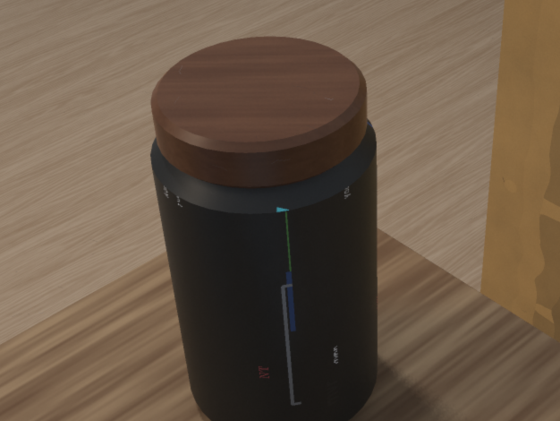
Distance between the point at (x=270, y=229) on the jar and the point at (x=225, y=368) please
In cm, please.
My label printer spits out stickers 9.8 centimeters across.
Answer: ~6.1 centimeters.
